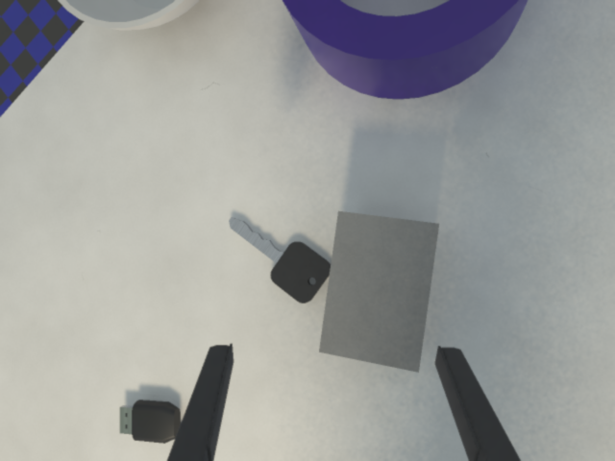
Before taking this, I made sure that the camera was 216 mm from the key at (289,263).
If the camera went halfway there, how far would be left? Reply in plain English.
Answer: That comes to 108 mm.
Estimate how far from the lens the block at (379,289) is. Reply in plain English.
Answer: 174 mm.
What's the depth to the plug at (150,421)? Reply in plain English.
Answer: It's 225 mm away.
